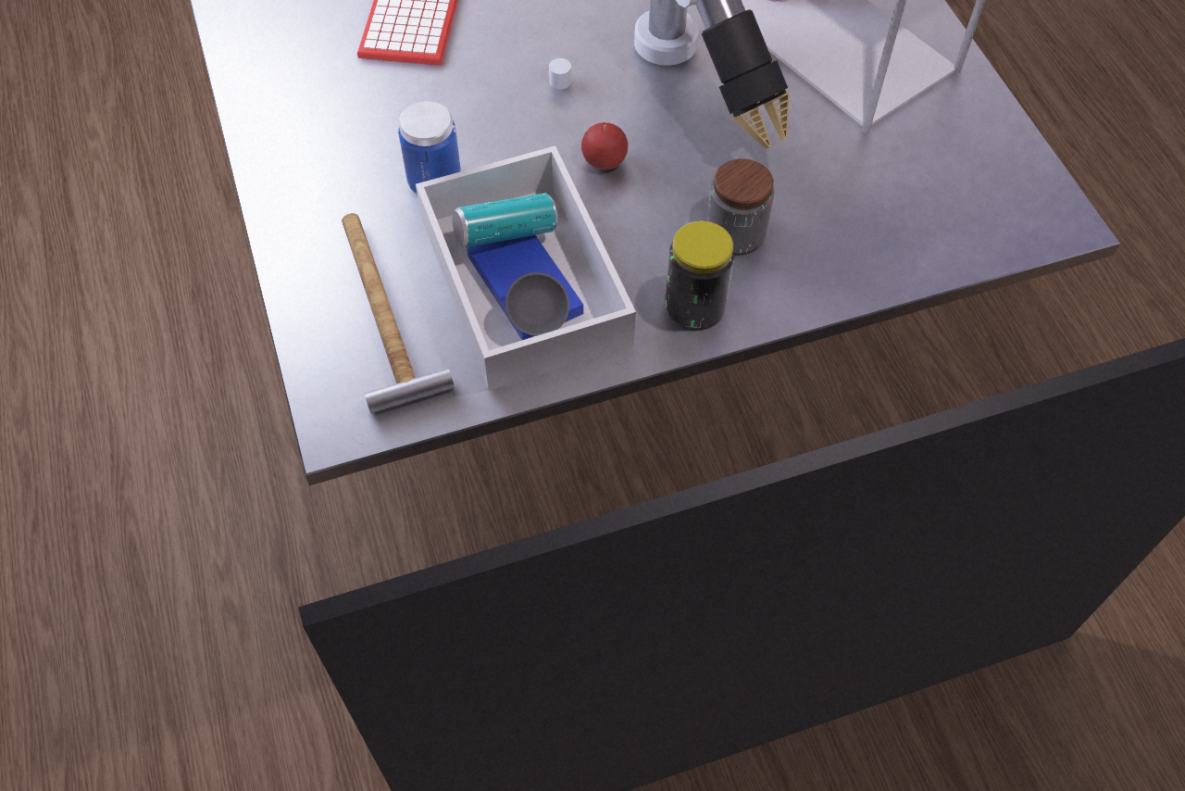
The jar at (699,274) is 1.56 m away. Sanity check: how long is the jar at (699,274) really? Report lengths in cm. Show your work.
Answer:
Depth = 156.0 cm, as given
Endpoints: (694, 327), (705, 221)
Apparent size = sqrt((705 - 694)^2 + (327 - 221)^2) = 107 px
Focal length: about 1220 px
Physical size = depth * apparent size / focal length = 156.0 * 107 / 1220 = 13.7 cm
